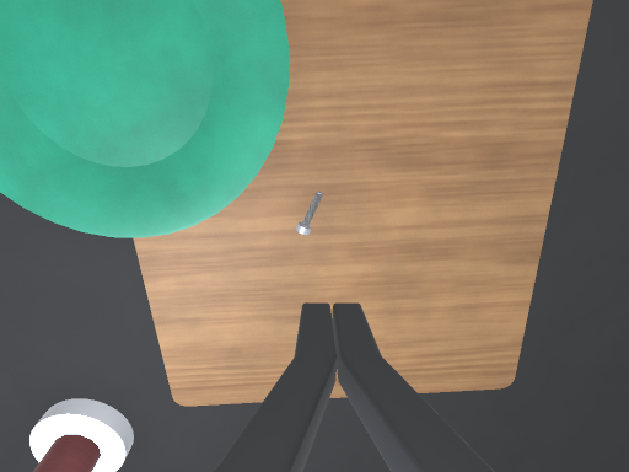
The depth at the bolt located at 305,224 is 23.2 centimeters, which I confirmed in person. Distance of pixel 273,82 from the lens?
~19.6 centimeters
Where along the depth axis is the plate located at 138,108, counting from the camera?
~20.7 centimeters
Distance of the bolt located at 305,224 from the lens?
23.2 centimeters
